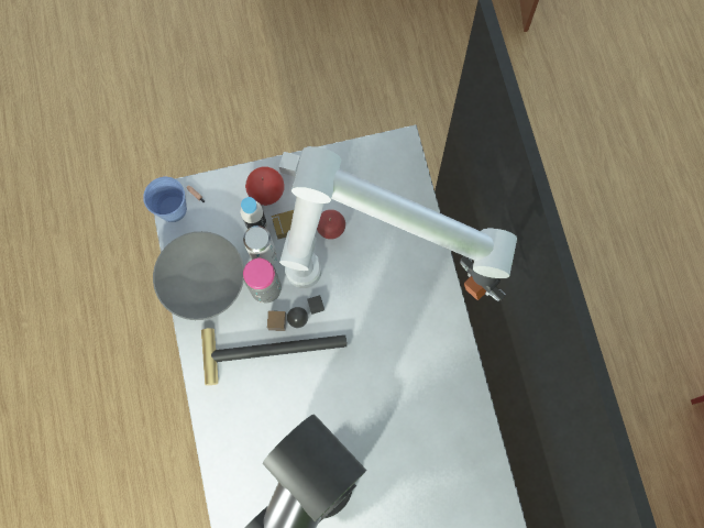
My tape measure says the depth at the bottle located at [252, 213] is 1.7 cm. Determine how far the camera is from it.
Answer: That 1.7 cm doesn't fit this picture. I'd estimate 1.68 metres.
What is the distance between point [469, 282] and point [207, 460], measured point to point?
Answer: 0.62 metres.
